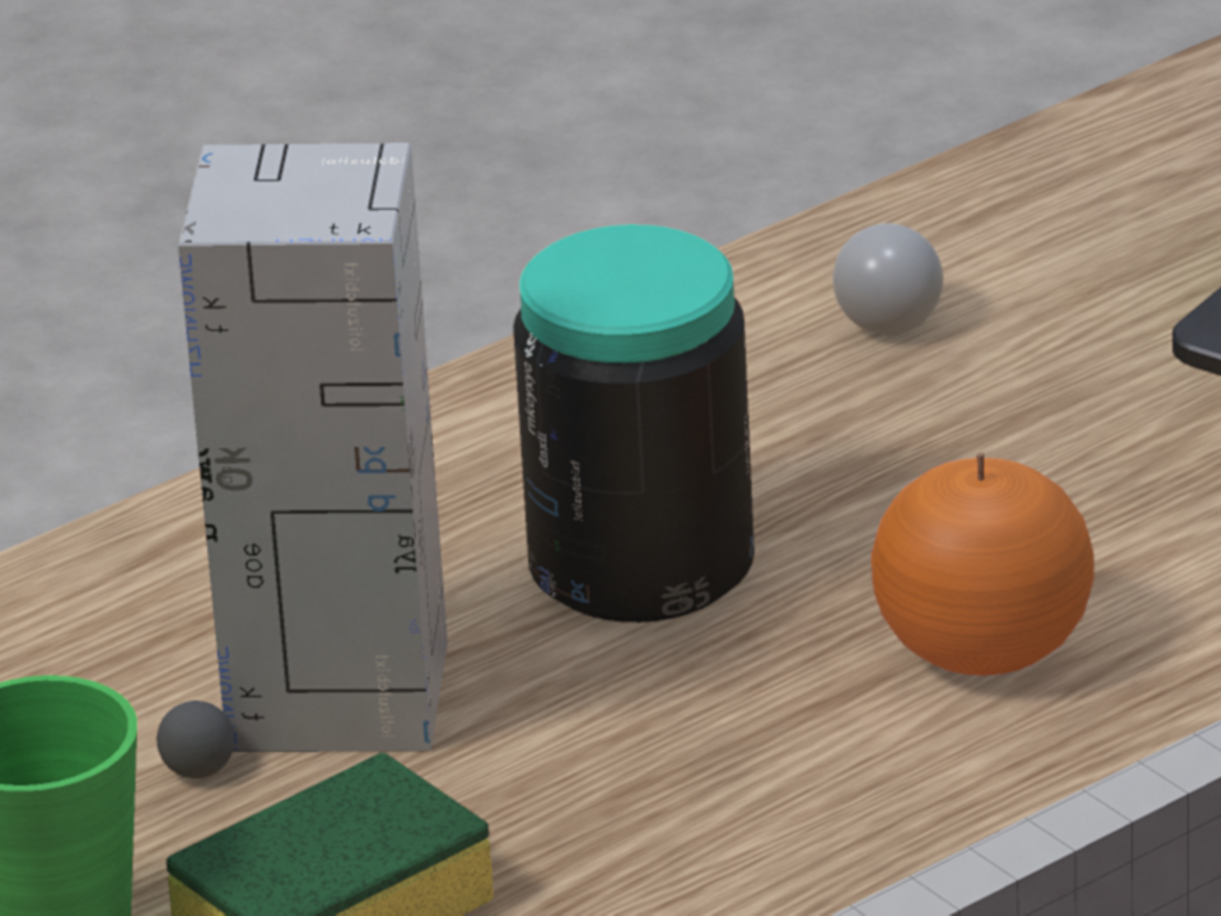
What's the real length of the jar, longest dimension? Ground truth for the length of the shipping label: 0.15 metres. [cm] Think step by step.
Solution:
Distance ≈ 223.2 cm
Edge pixels: (622, 224), (647, 621)
Apparent size = √((647 - 622)² + (621 - 224)²) = 398 px
Focal length ≈ 6250 px
Real size = distance · apparent size / focal length = 223.2 · 398 / 6250 = 14.2 cm
